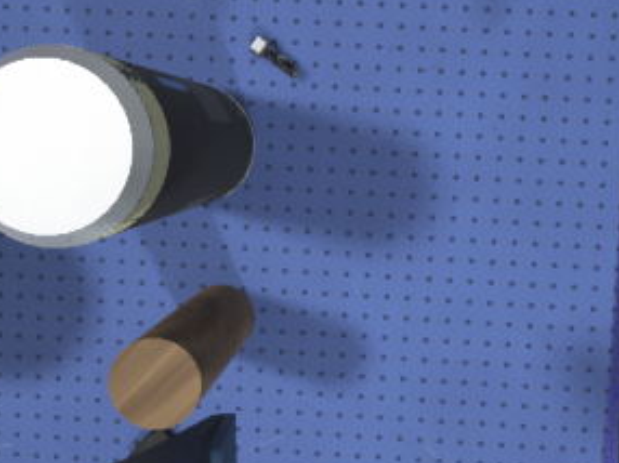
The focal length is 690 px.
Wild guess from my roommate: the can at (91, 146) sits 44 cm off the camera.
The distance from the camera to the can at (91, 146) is 18 cm.
